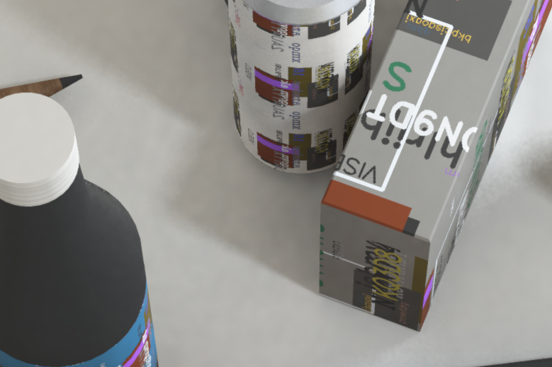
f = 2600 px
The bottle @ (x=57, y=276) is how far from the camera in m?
0.825m
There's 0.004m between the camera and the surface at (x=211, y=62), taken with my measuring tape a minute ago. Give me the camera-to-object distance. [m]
0.004m can't be right. It looks like about 1.044m.
